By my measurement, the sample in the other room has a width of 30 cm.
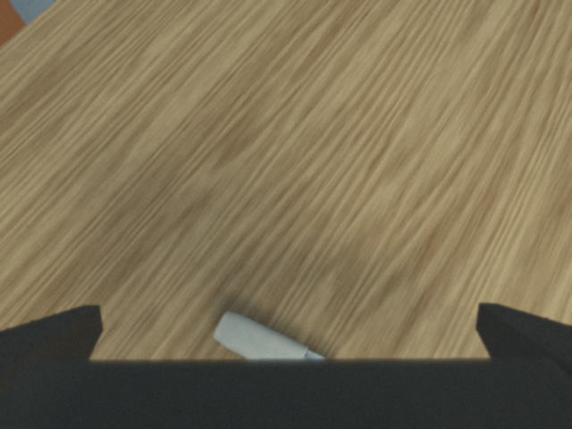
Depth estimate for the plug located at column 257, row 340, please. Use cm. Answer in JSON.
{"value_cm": 17.5}
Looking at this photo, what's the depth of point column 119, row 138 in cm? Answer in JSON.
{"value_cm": 24}
